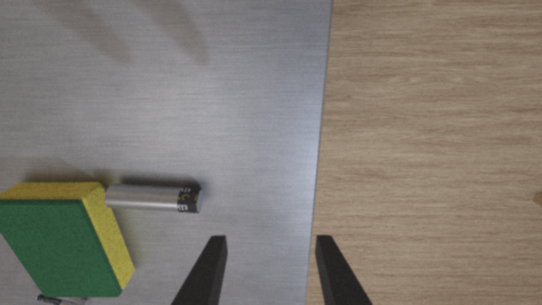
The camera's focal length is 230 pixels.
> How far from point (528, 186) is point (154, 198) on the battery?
1565 mm
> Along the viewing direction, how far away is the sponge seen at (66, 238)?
170 mm
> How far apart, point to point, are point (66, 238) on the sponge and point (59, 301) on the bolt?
126 mm
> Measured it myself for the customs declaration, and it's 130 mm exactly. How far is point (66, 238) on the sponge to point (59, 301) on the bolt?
130 mm
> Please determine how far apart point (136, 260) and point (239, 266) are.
98 mm
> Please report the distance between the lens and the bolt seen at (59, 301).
242 mm
